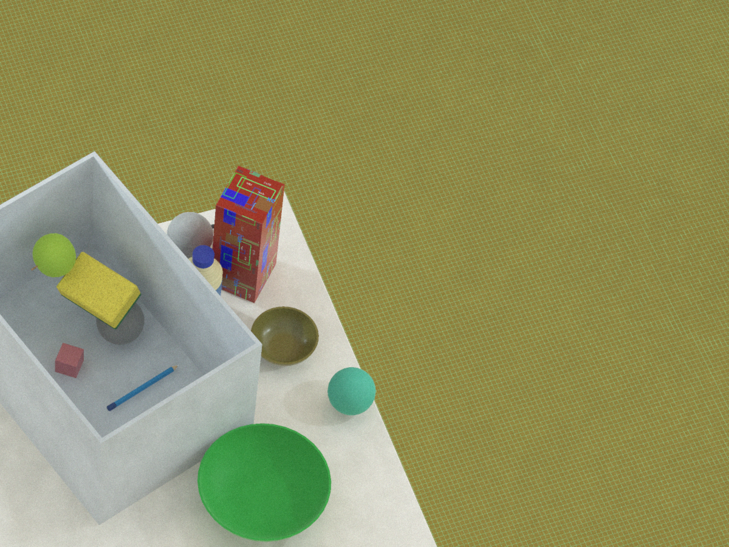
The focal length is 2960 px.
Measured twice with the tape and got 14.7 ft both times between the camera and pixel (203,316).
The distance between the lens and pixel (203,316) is 14.7 ft.
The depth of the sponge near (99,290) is 14.9 ft.
